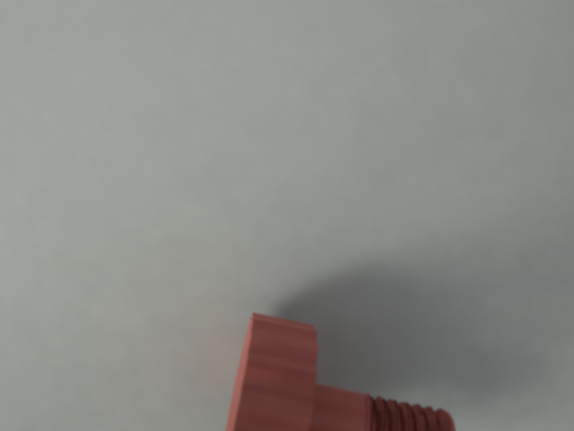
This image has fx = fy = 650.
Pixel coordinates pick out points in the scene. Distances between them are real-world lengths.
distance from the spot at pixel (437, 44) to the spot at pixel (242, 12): 5.1 cm
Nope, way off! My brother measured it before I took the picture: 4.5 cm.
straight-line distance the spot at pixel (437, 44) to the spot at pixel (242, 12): 4.5 cm
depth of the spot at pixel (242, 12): 14.7 cm
